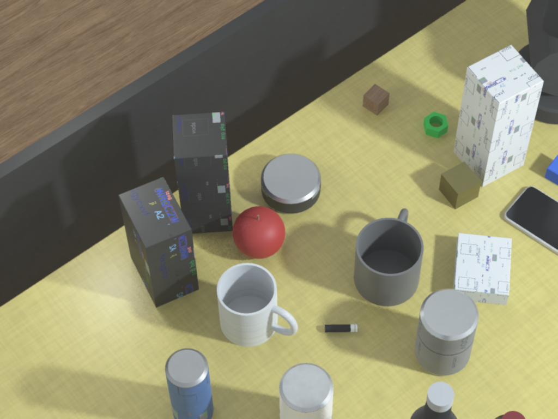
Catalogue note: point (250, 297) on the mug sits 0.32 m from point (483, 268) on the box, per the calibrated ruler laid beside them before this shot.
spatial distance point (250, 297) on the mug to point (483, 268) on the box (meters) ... 0.32
